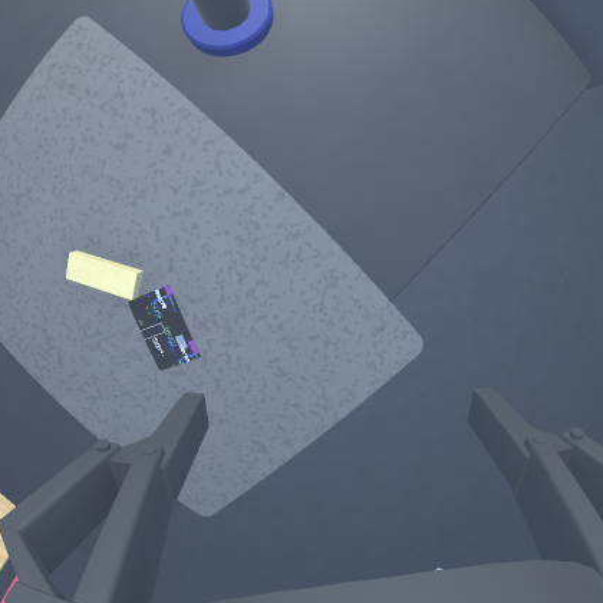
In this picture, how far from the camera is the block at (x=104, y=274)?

34.5 cm.

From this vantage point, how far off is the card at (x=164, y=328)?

37.7 cm.

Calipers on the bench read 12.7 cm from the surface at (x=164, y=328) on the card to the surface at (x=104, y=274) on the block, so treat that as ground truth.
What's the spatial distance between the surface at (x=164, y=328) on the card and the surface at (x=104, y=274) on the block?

12.7 cm.

